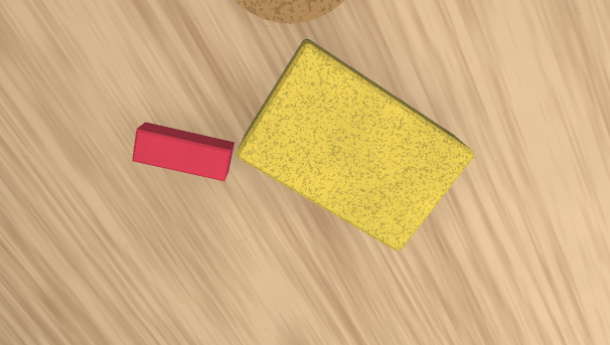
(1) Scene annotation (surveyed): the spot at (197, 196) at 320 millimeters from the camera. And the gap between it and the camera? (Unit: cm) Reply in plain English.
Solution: You said it's 32 cm.
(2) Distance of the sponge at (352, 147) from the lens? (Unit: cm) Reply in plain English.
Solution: That's 27.2 cm.
